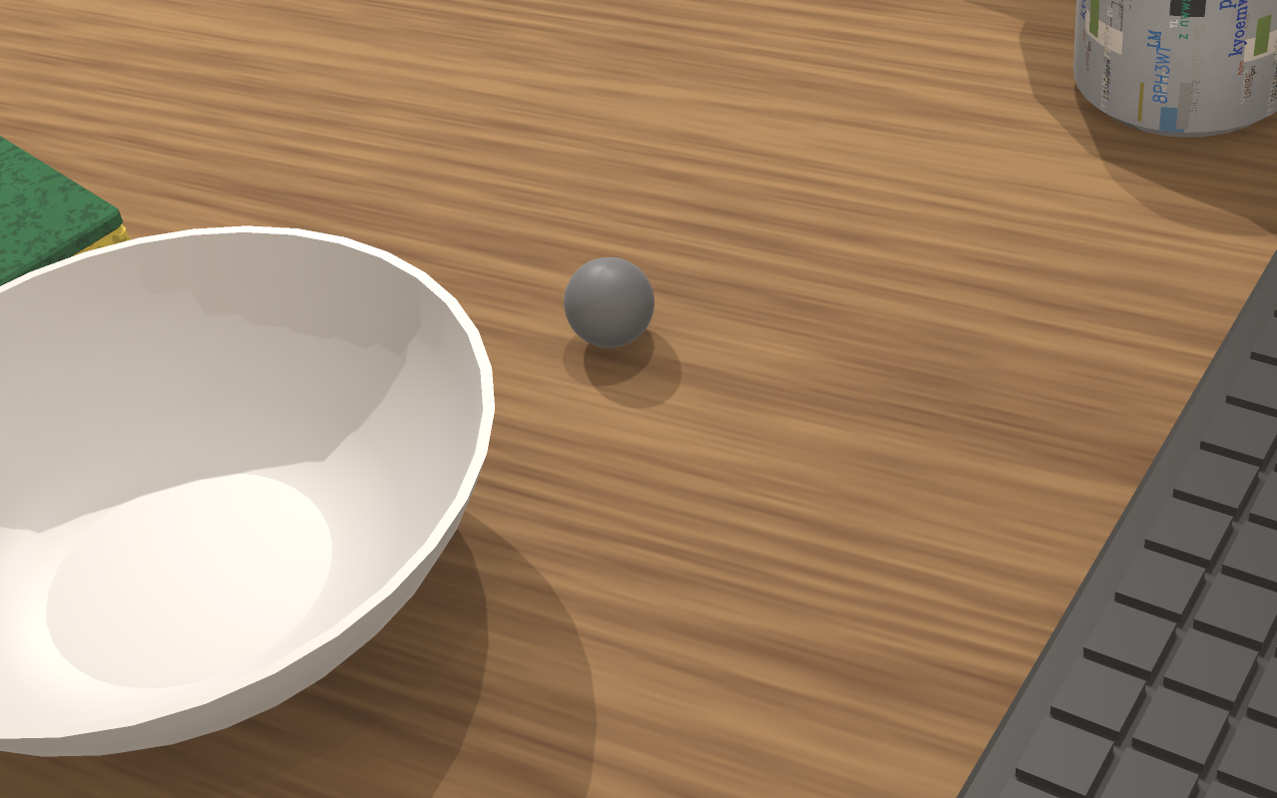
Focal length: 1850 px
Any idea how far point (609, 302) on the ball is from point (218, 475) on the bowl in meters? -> Estimated: 0.121 meters.
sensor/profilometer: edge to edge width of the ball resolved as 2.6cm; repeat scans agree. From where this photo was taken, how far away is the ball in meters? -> That's 0.53 meters.
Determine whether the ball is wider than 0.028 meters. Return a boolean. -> False
